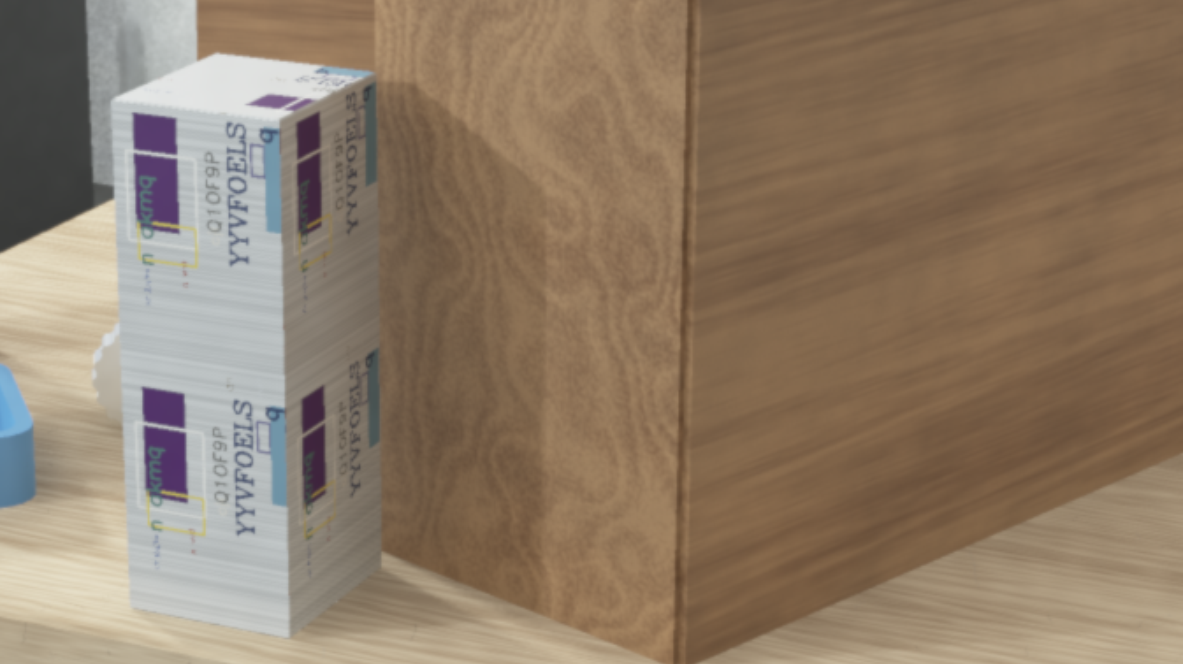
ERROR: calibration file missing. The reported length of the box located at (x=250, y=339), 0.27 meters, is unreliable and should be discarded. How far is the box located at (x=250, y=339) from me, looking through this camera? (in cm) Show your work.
True span: about 20.8 cm
Endpoints: (243, 56), (249, 629)
Span in pixels = sqrt((249 - 243)^2 + (629 - 56)^2) = 573 px
Focal length: about 3290 px
Distance = focal length * true span / span in pixels = 3290 * 20.8 / 573 = 119.4 cm
